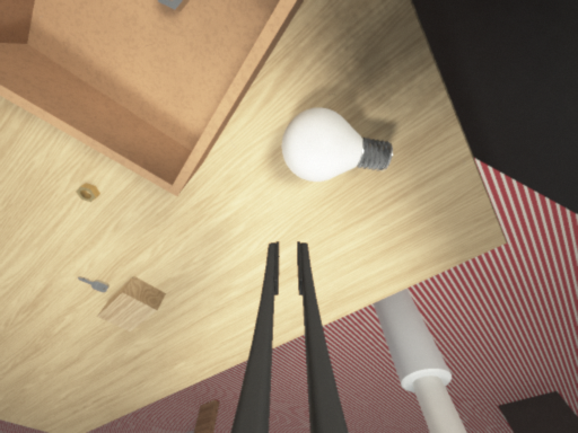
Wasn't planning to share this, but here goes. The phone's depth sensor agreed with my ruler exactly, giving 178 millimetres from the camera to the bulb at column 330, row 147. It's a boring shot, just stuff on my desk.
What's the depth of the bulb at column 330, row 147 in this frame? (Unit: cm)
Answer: 17.8 centimeters
